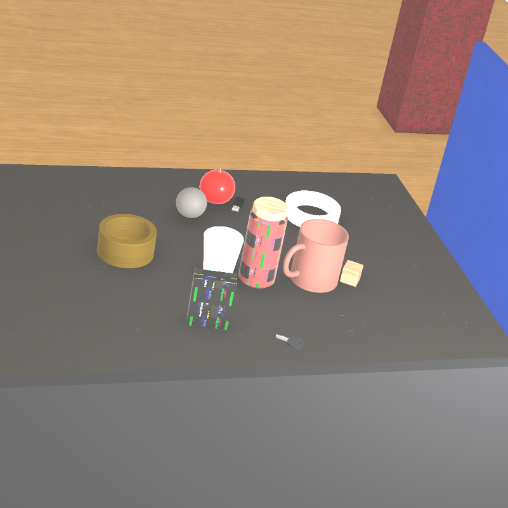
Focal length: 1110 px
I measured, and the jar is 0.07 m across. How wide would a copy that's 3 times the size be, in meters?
0.21 m

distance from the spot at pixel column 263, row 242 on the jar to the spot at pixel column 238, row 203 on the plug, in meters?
0.32 m

